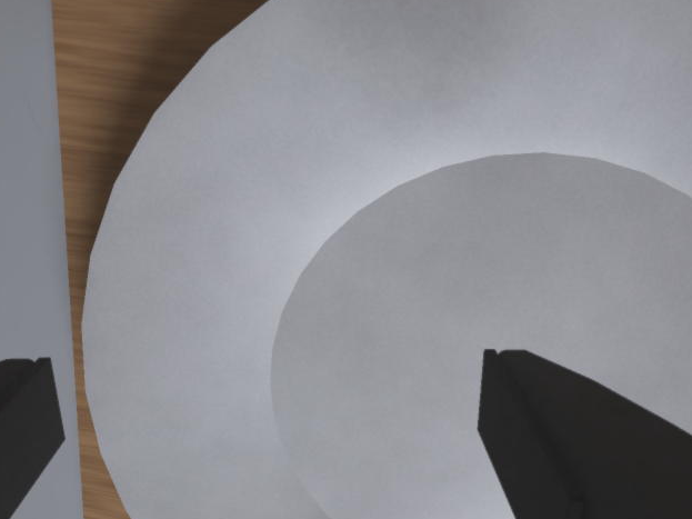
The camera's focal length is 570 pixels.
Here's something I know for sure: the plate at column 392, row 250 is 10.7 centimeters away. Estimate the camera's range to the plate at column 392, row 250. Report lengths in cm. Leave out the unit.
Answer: 10.7
